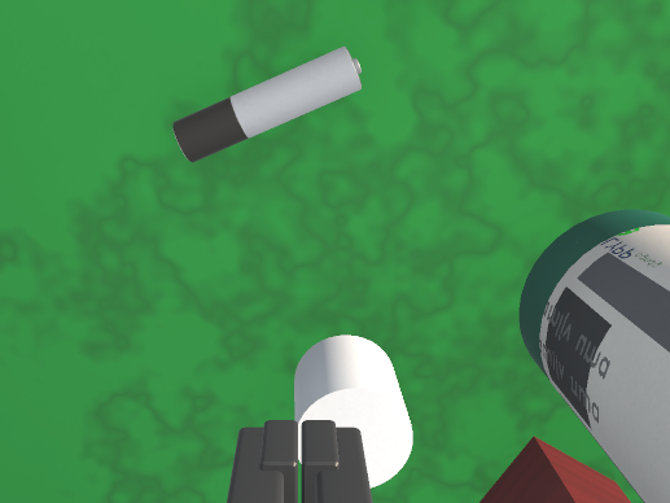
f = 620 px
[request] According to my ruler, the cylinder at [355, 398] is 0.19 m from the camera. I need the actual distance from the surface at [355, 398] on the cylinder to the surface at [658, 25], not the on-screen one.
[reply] I get 0.149 m.
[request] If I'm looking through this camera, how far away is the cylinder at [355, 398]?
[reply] That's 0.19 m.
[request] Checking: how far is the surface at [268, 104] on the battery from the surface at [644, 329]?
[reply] Straight line: 0.118 m.
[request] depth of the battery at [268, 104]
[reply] It's 0.183 m away.
